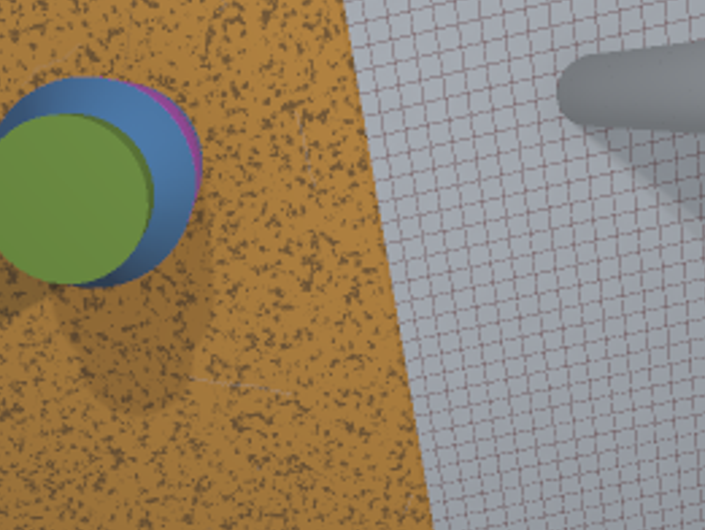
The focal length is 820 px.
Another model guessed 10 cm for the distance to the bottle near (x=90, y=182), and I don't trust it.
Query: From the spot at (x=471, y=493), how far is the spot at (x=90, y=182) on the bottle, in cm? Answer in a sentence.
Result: The segment joining the spot at (x=90, y=182) on the bottle and the spot at (x=471, y=493) has a length of 119 cm.
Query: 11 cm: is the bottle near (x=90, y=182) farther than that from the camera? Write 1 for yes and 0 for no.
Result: 1
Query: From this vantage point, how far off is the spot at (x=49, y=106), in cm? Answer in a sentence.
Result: Measured from the camera, the spot at (x=49, y=106) is 16 cm away.
